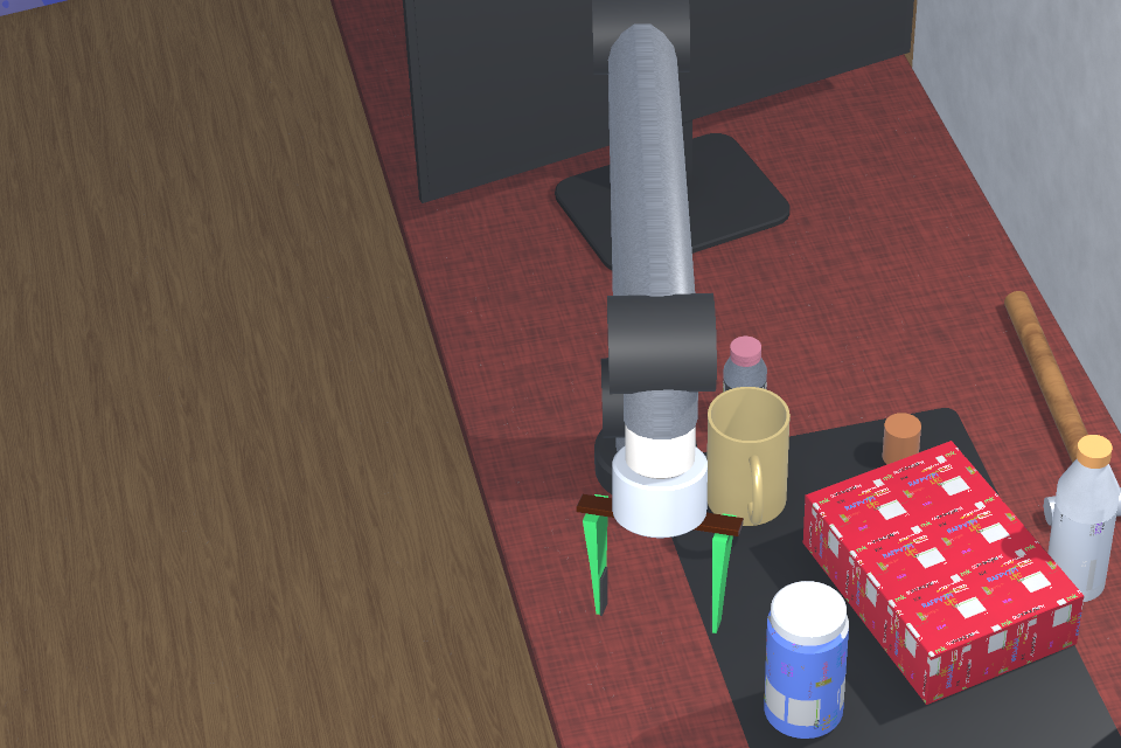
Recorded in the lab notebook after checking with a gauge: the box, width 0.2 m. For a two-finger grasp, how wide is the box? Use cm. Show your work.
Physical size = 20.0 cm, as given
No estimate is needed, so the answer is 20.0 cm.
